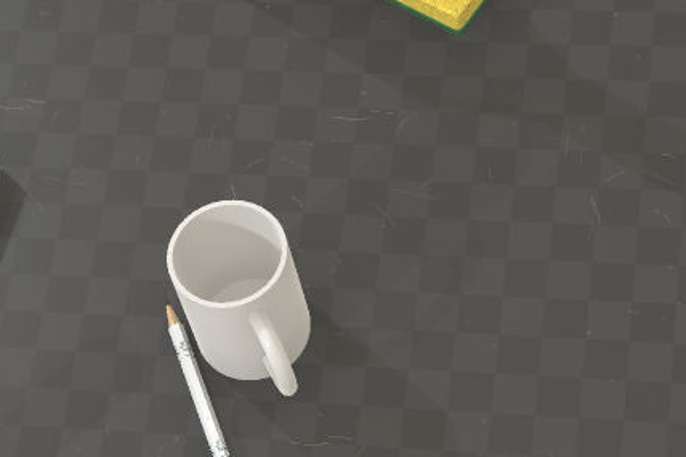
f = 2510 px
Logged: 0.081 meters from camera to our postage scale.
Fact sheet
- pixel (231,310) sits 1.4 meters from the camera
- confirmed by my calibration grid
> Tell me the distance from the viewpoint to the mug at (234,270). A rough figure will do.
1.5 meters.
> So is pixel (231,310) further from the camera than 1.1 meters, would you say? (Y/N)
Y.
